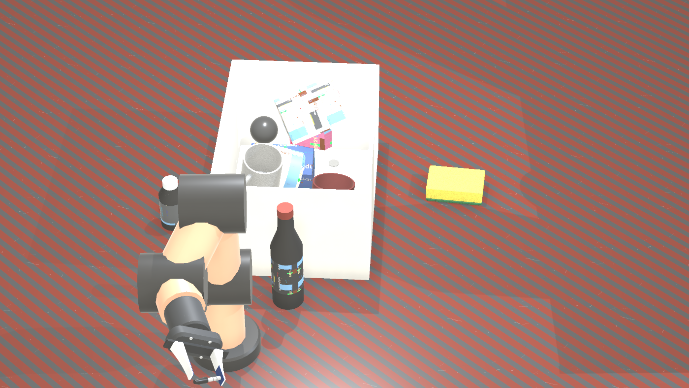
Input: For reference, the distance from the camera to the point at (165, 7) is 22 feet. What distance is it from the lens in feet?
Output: 22 feet
